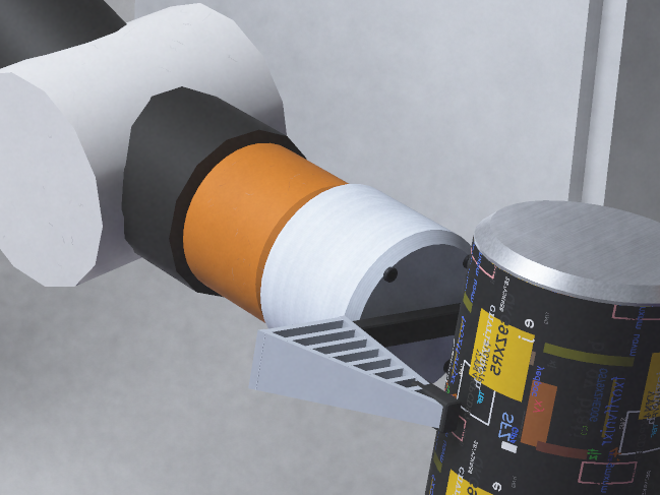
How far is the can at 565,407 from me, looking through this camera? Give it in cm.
Estimated at 89.2 cm.
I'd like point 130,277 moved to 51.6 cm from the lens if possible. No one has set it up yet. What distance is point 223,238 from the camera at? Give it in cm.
The camera is 101 cm from point 223,238.
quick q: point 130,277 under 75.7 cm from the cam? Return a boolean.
false
